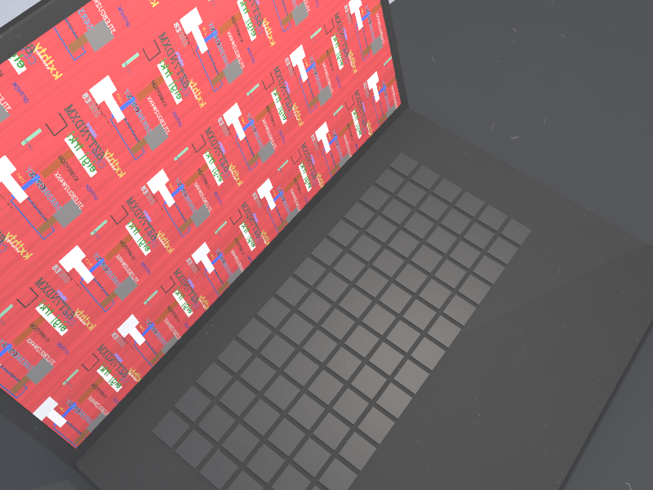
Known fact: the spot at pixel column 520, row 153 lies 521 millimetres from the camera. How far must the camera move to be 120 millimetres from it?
401 millimetres
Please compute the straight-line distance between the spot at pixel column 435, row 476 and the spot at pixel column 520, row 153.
approx. 267 millimetres
